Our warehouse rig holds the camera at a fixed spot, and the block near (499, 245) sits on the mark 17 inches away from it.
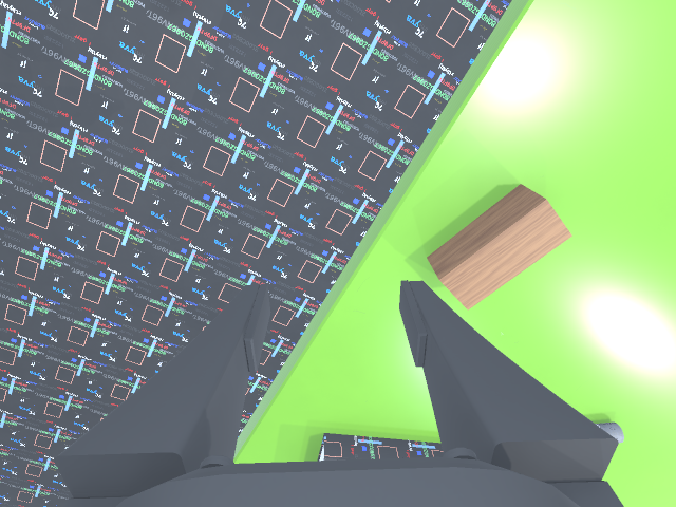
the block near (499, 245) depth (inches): 17
